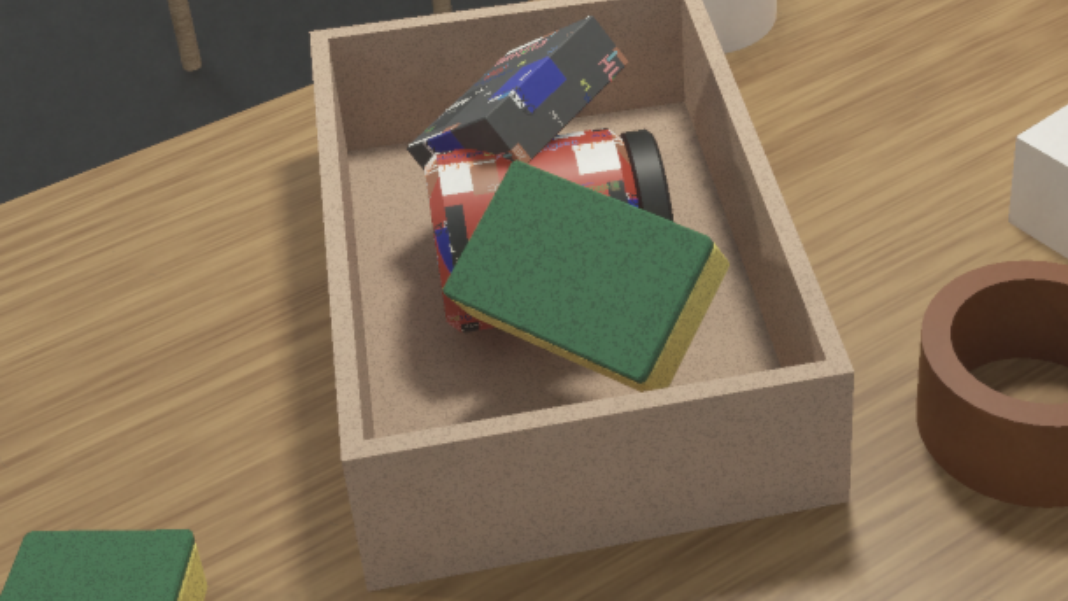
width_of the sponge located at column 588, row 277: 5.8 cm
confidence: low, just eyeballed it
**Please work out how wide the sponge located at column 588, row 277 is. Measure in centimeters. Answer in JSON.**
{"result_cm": 6.7}

